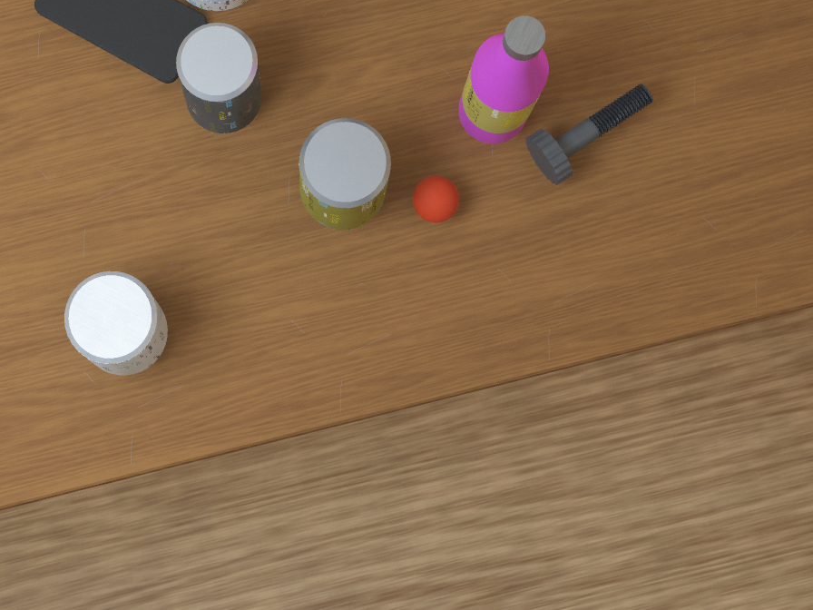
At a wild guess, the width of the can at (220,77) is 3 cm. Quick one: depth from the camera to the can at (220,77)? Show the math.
True span ≈ 6.3 cm
Edges: (183, 88), (258, 67)
Span in the image = sqrt((258 - 183)^2 + (88 - 67)^2) = 78 px
Focal length ≈ 1730 px
Depth = focal length * true span / span in the image = 1730 * 6.3 / 78 = 139.7 cm
